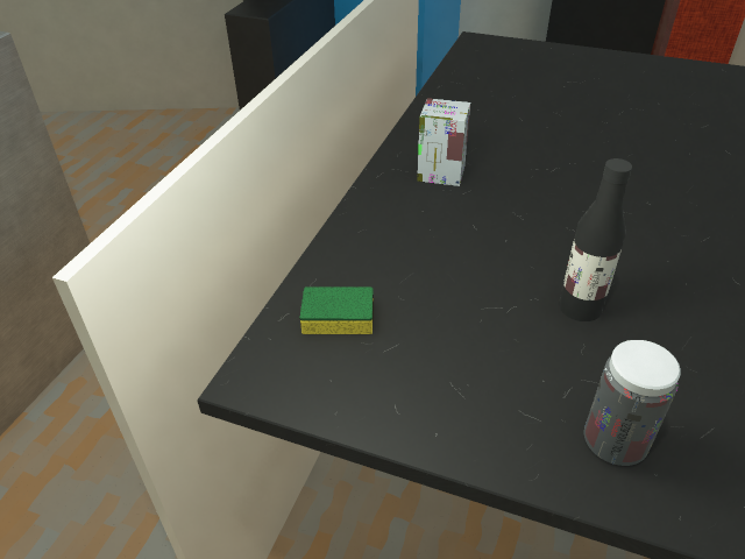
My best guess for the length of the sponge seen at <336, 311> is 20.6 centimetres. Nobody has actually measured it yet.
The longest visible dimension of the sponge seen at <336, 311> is 9.6 centimetres.
